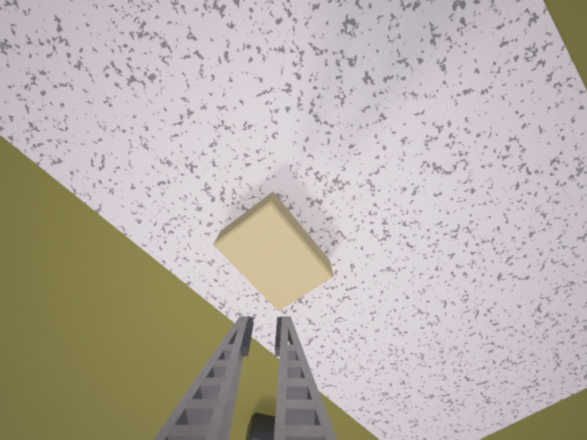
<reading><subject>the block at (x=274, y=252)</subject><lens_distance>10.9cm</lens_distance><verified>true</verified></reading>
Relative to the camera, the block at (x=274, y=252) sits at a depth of 10.9cm.
